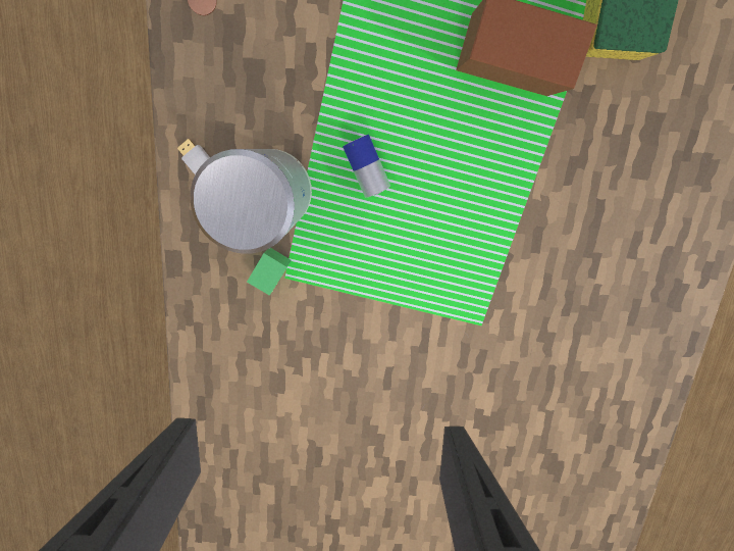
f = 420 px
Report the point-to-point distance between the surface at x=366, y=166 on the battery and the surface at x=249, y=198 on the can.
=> Roughly 11.9cm
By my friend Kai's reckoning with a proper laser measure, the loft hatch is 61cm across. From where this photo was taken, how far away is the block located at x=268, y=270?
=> Roughly 39.9cm
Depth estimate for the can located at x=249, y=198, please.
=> Roughly 29.6cm
